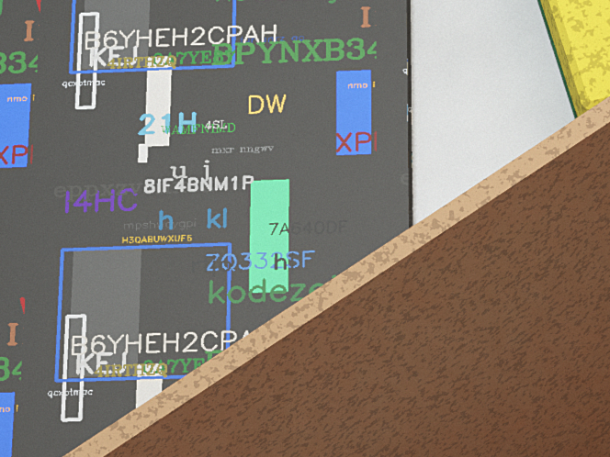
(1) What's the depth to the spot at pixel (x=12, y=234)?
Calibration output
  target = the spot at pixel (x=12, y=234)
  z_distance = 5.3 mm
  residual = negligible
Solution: 5.3 mm can't be right. It looks like about 920 mm.
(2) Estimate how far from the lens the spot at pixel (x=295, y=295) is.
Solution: 903 mm.
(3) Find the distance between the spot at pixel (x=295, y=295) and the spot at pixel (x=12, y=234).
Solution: 86 mm.
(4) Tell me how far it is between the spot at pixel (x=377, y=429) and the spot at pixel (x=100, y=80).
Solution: 230 mm.
